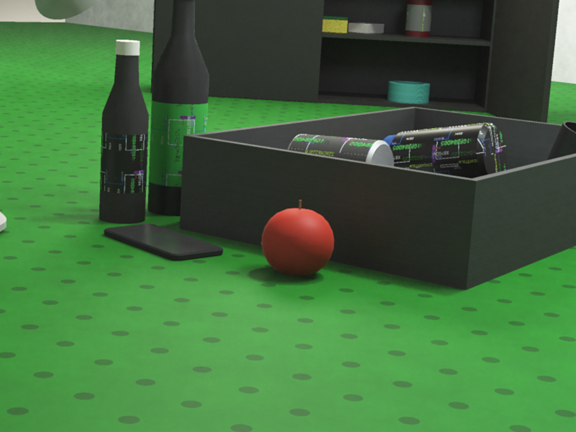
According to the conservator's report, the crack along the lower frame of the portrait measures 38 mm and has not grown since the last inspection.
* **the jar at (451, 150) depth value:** 1492 mm
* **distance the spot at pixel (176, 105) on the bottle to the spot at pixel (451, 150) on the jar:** 364 mm
